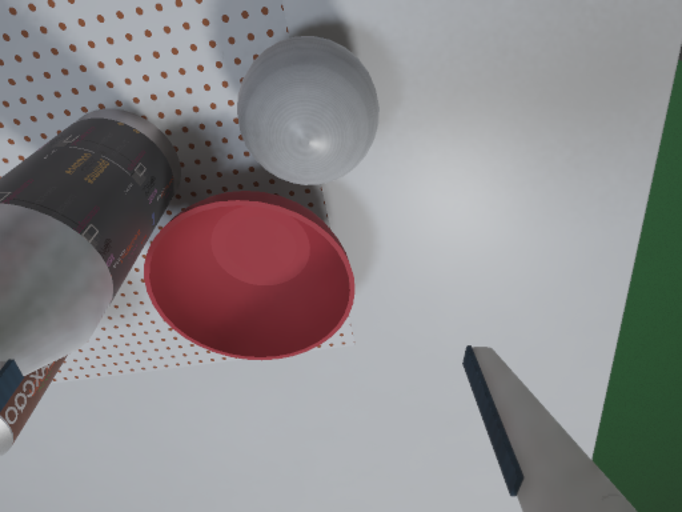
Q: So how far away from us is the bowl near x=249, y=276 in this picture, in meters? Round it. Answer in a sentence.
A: The distance between the lens and the bowl near x=249, y=276 is 0.31 m.
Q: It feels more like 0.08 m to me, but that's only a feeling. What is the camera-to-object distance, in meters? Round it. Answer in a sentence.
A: The distance between the lens and the bowl near x=249, y=276 is 0.31 m.
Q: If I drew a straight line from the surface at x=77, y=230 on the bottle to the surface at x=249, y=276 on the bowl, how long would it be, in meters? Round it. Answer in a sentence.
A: Measured in 3D, the distance from the surface at x=77, y=230 on the bottle to the surface at x=249, y=276 on the bowl is 0.15 m.
